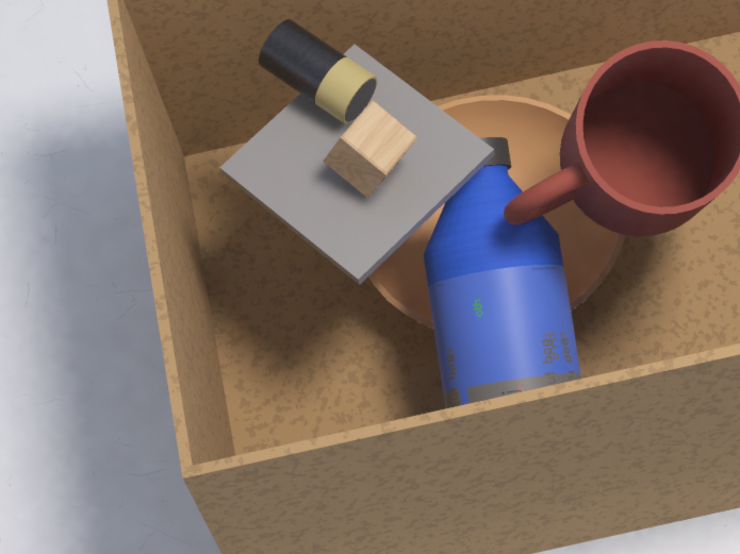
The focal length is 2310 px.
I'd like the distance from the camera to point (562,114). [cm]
114.7
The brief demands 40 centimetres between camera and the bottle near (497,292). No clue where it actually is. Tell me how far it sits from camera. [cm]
103.4
